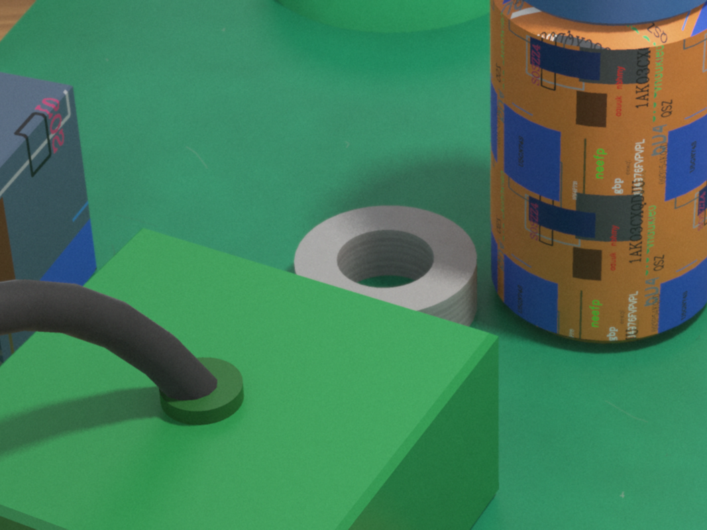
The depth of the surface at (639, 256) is 0.725 metres.
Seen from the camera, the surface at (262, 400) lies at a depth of 0.639 metres.
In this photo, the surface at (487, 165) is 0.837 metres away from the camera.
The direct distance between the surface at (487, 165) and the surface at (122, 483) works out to 0.265 metres.
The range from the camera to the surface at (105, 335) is 0.608 metres.
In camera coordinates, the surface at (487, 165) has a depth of 0.837 metres.
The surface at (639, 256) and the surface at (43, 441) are 0.204 metres apart.
